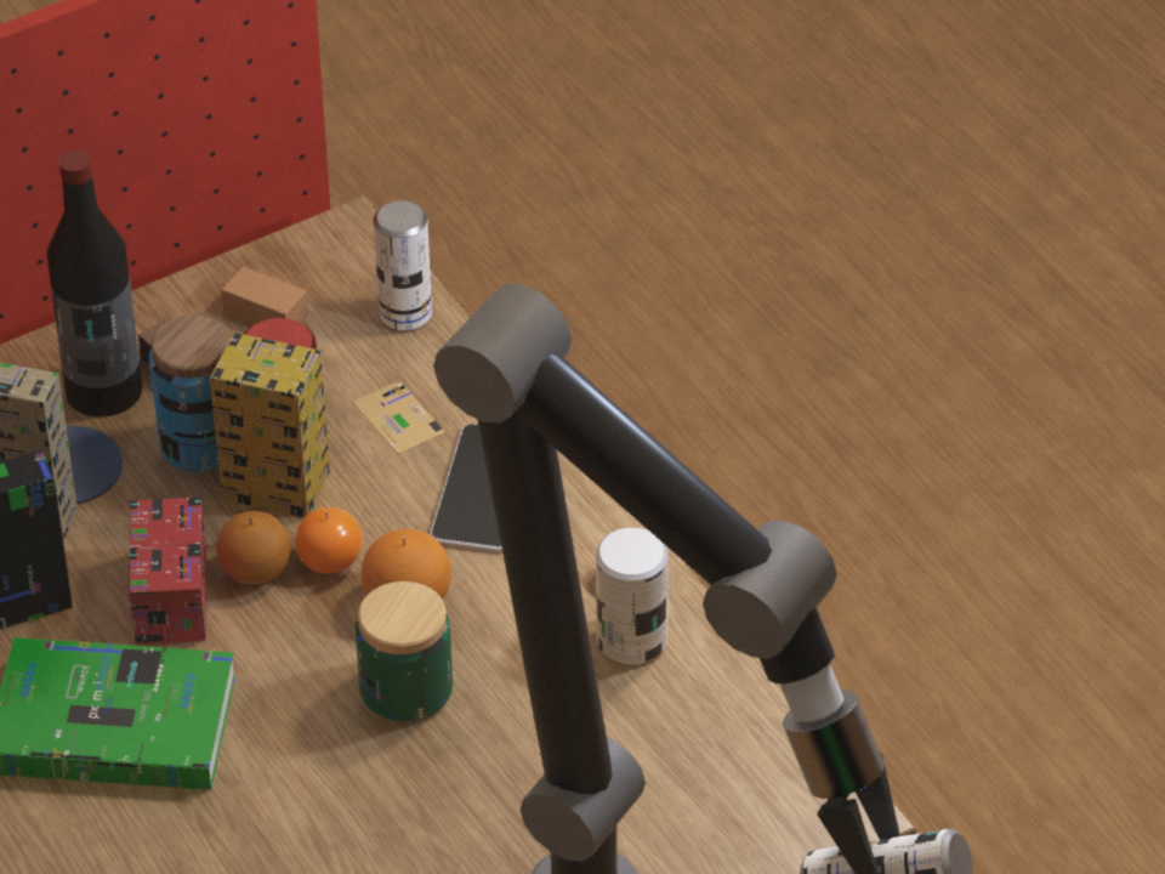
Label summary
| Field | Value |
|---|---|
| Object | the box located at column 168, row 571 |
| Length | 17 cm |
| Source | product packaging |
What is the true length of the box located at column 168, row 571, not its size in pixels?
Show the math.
True size = 17.0 cm (as stated)
There's nothing to calculate: the length is 17.0 cm.
